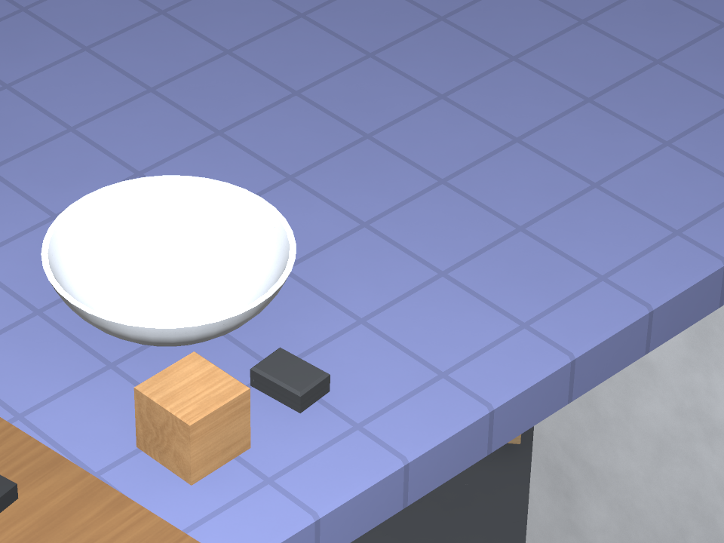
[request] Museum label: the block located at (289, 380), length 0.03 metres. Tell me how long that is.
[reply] 0.03 metres end to end.
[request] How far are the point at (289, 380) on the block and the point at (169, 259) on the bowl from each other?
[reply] Straight line: 0.11 metres.
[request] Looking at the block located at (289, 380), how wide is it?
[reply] 0.02 metres
